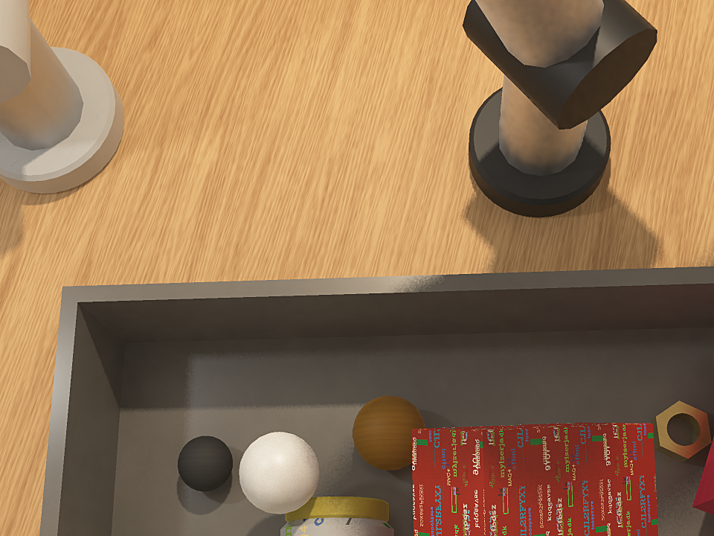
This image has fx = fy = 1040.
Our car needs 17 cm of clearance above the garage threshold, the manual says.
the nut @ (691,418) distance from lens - 80 cm.
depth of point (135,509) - 83 cm.
